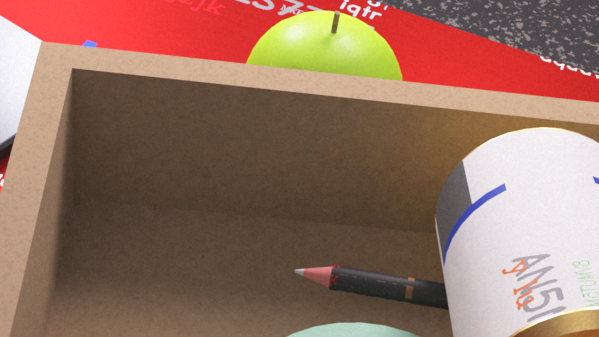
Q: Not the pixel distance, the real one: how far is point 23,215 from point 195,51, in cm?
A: 21 cm
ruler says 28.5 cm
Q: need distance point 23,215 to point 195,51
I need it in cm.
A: 28.5 cm
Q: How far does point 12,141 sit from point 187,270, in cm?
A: 13.8 cm
